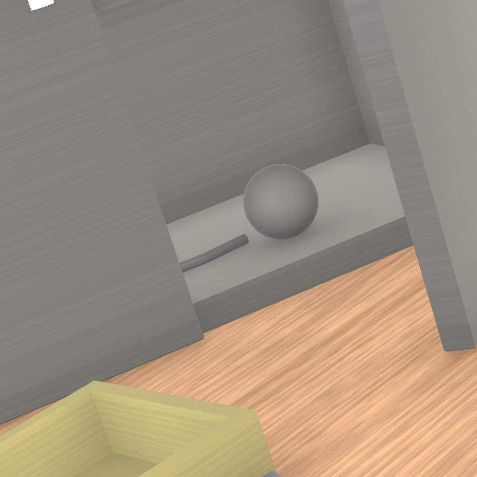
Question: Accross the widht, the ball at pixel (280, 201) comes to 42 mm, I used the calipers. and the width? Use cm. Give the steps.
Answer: Physical size = 4.2 cm (from the question)
Answer: 4.2 cm
